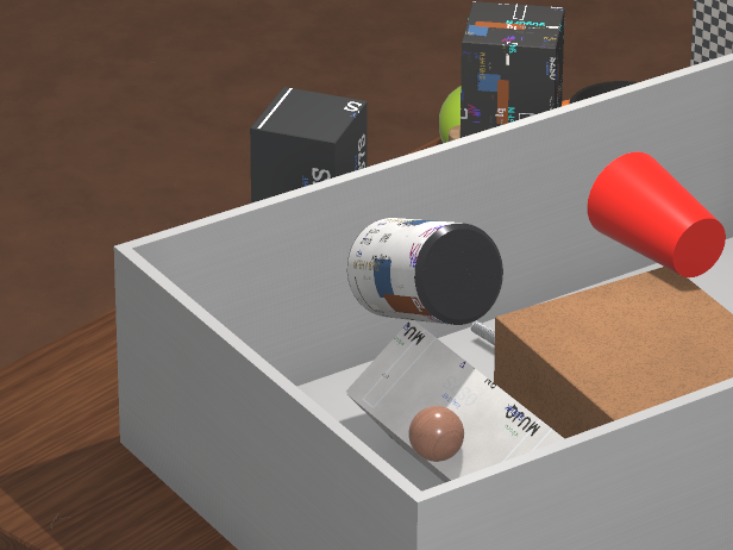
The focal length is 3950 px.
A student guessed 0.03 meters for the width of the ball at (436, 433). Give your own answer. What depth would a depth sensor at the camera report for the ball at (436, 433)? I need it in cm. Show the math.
Physical span ≈ 3.9 cm
Endpoints: (417, 453), (456, 414)
Span in pixels = √((456 - 417)² + (453 - 414)²) = 55 px
Distance = focal length × physical span / span in pixels = 3950 × 3.9 / 55 = 280.1 cm
